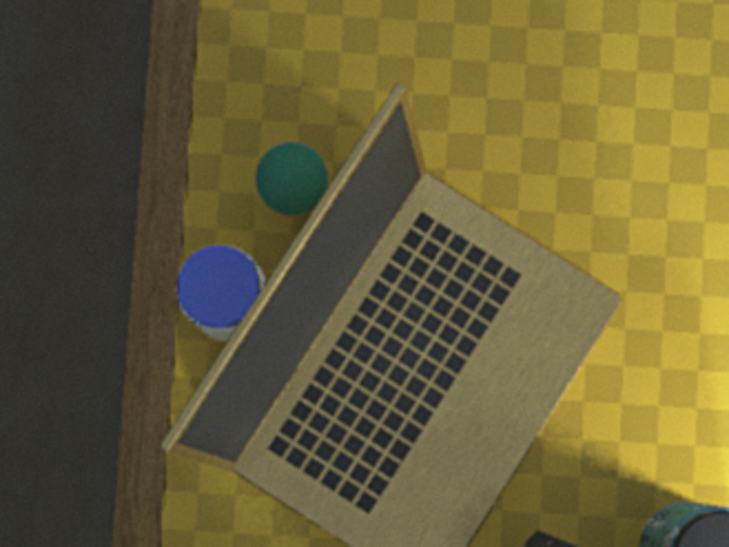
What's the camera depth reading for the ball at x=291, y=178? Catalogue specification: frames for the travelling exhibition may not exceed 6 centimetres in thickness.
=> 107.2 centimetres
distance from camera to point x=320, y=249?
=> 95.9 centimetres
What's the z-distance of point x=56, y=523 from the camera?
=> 162 centimetres
